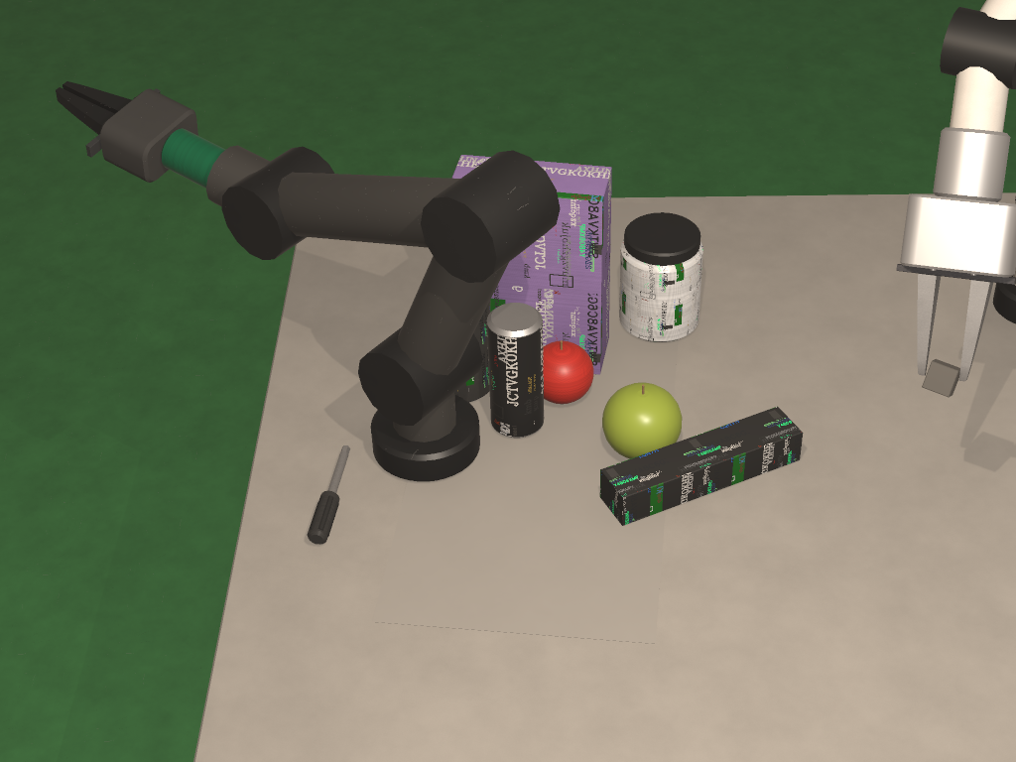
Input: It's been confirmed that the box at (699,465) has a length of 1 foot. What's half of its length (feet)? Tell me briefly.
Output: Going by the figure you gave, it's 0.5 feet.
